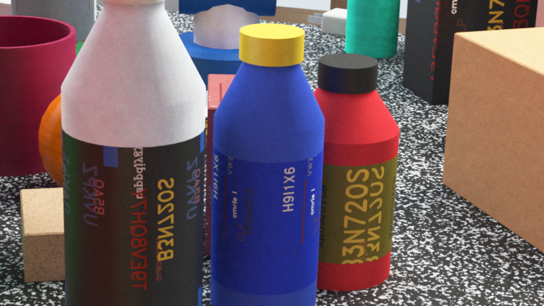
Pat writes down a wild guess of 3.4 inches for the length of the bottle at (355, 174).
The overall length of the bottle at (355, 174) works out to 4.7 inches.
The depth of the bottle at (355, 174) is 24.3 inches.
